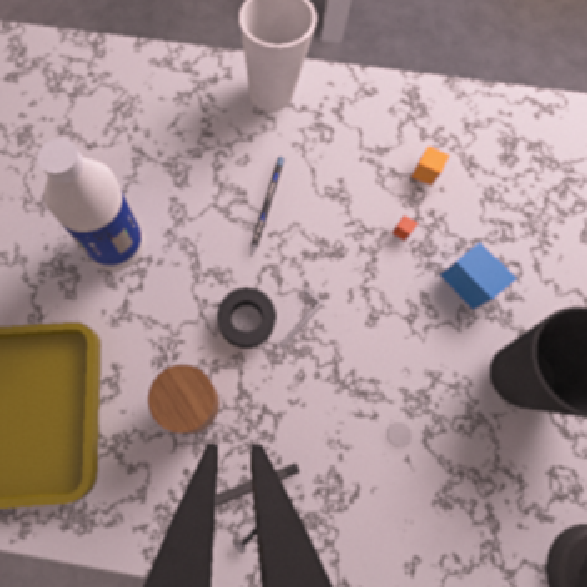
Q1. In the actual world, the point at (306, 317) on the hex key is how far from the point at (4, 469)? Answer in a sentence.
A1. The straight-line distance between the point at (306, 317) on the hex key and the point at (4, 469) is 12.8 inches.

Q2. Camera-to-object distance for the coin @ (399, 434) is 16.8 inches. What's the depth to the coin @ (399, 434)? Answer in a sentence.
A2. The z-distance from the camera to the coin @ (399, 434) is 16.8 inches.

